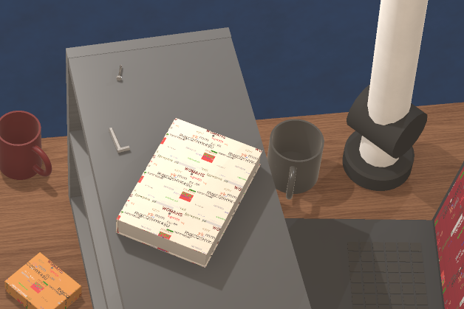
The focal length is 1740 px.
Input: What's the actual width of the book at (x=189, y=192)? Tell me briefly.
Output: I'd put it at 0.13 meters.
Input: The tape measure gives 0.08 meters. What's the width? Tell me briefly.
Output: It's 0.08 meters, as stated.
